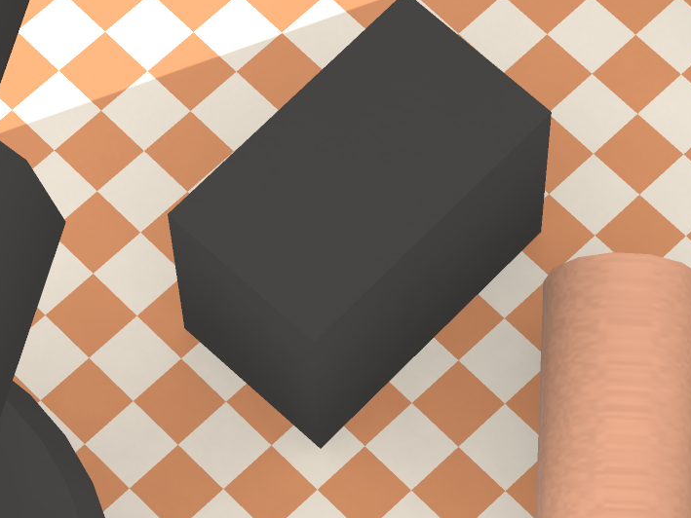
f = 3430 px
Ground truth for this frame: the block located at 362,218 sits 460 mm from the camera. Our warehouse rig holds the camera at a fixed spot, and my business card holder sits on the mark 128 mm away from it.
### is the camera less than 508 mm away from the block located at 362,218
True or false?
True.

